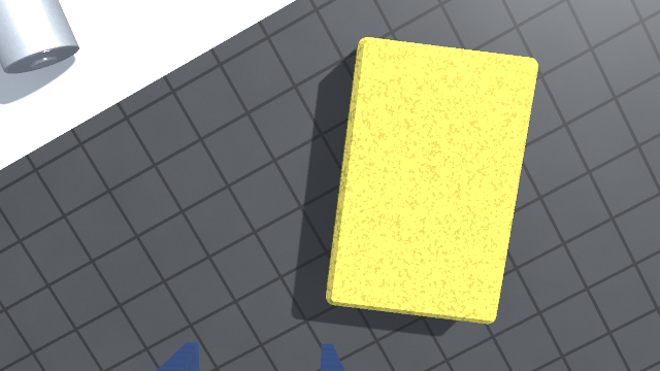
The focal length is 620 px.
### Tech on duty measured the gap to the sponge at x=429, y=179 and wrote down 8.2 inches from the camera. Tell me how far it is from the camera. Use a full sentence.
Seen from the camera, the sponge at x=429, y=179 lies at a depth of 8.2 inches.

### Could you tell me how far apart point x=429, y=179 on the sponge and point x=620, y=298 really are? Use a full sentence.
Taking depth into account, point x=429, y=179 on the sponge and point x=620, y=298 are 3.8 inches apart.

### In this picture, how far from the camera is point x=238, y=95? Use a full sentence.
Point x=238, y=95 is at a depth of 9.1 inches.

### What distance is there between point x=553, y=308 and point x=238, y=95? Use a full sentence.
As the crow flies, point x=553, y=308 to point x=238, y=95 is 5.8 inches.

